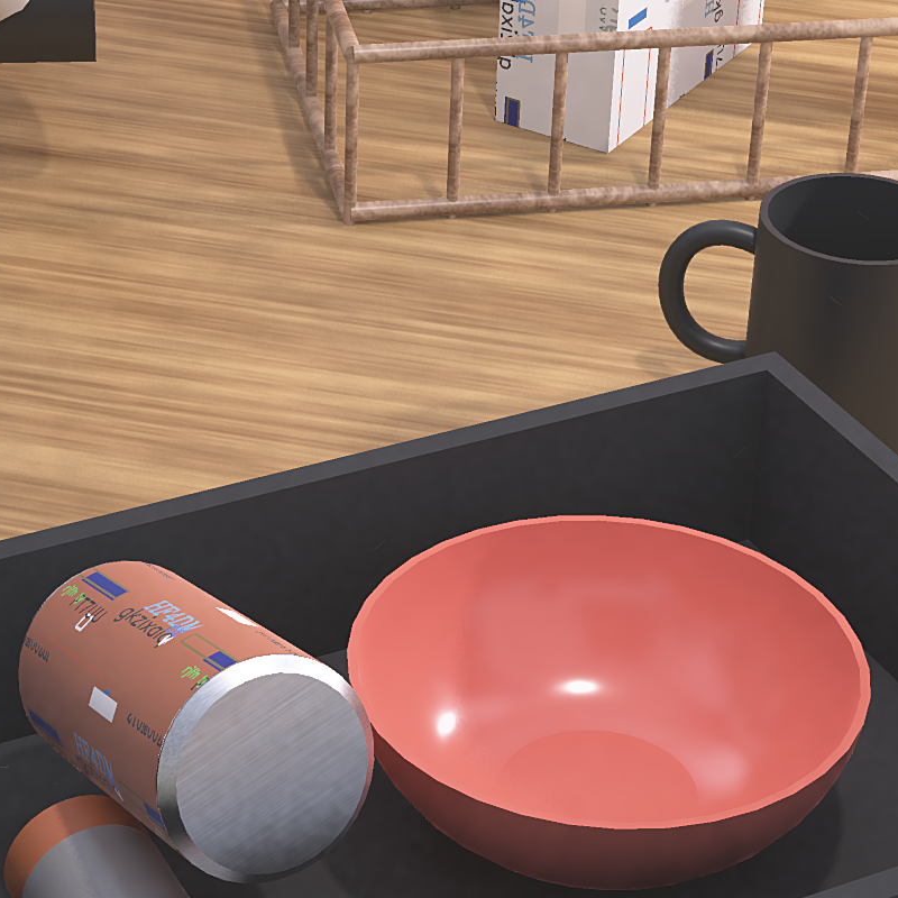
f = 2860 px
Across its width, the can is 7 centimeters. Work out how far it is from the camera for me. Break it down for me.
Physical size = 7.0 cm (given)
Opposite edges: (131, 813), (256, 624)
Apparent size = √((256 − 131)² + (813 − 624)²) = 227 px
Distance = focal length × physical size / apparent size = 2860 × 7.0 / 227 = 88.2 cm
